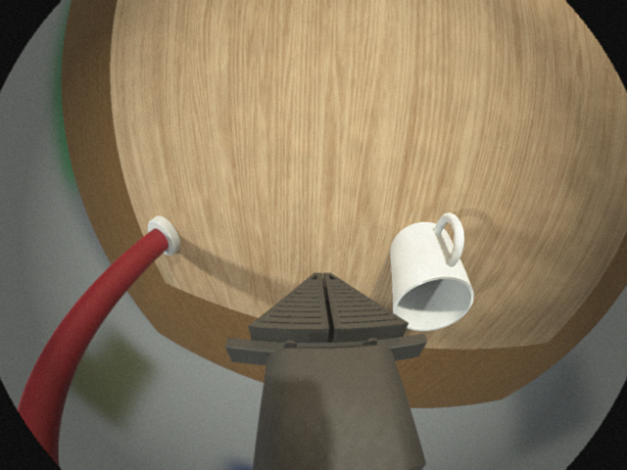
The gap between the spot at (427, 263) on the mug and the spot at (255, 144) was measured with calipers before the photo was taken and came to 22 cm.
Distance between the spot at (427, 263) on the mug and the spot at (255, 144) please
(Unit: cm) 22
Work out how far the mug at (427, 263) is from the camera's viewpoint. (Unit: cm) 17.1
